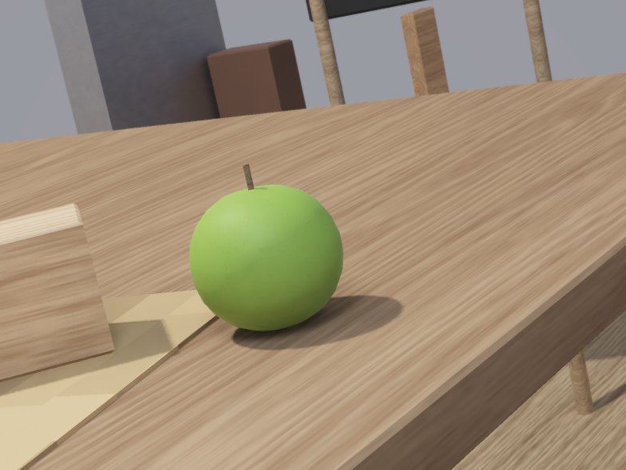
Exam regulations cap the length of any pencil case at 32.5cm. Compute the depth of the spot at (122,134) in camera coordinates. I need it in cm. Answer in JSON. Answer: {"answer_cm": 124.9}
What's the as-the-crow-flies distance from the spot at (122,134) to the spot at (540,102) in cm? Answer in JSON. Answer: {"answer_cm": 45.2}
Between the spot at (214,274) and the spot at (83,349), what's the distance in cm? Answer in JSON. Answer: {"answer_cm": 6.9}
